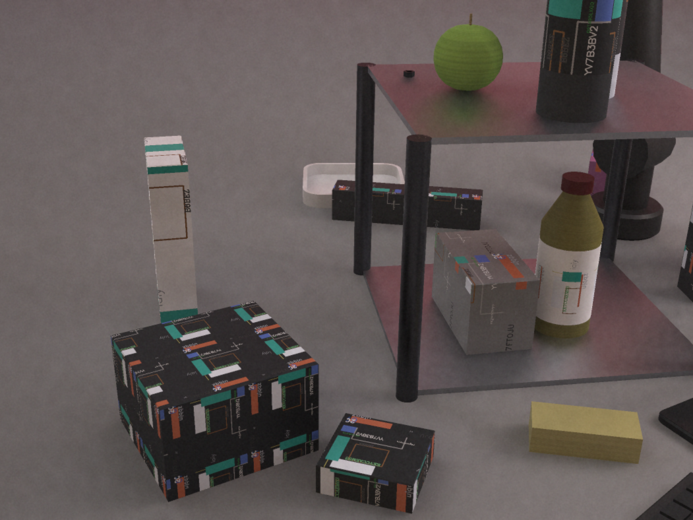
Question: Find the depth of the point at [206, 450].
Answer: 65.4 centimetres

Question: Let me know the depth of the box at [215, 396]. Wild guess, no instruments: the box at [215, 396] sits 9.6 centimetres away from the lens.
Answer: 64 centimetres

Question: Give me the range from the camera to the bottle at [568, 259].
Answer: 83.4 centimetres

